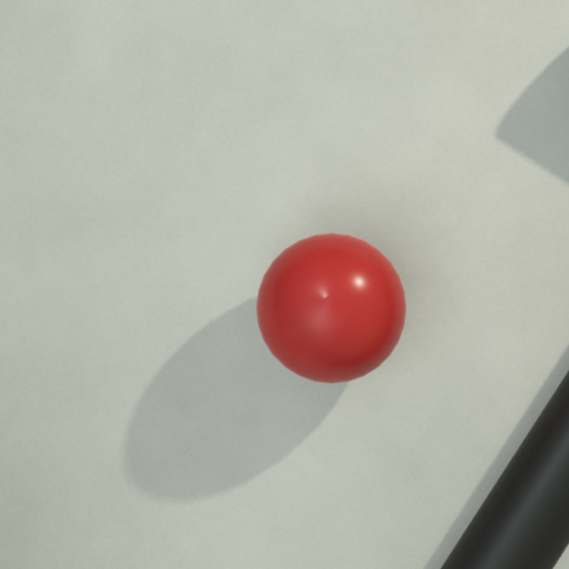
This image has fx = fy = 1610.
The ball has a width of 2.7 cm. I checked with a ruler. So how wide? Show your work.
Real size = 2.7 cm (as stated)
So the width is 2.7 cm.
